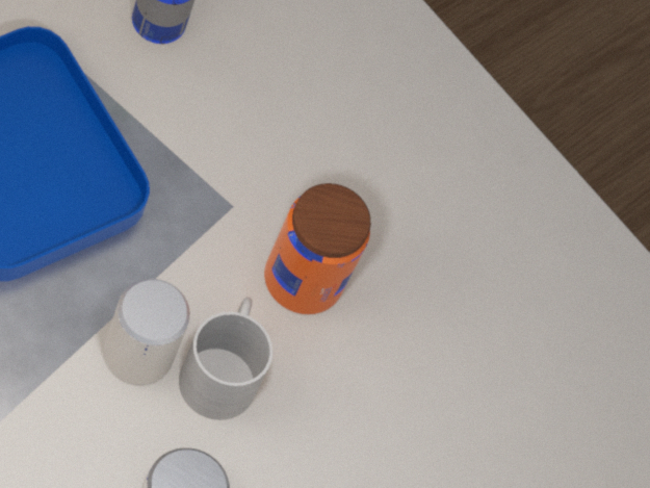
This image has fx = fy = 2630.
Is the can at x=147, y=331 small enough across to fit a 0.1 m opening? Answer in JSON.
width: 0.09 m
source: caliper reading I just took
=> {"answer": true}
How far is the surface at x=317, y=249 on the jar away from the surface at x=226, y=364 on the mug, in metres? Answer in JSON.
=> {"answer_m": 0.22}
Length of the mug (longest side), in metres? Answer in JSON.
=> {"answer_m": 0.15}
